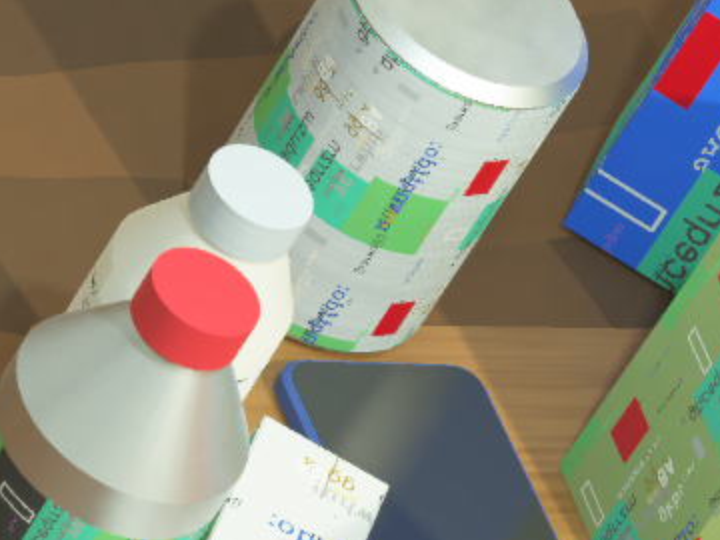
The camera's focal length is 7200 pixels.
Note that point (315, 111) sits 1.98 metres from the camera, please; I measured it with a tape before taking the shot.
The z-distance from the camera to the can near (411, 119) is 1.96 metres.
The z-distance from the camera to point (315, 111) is 1.98 metres.
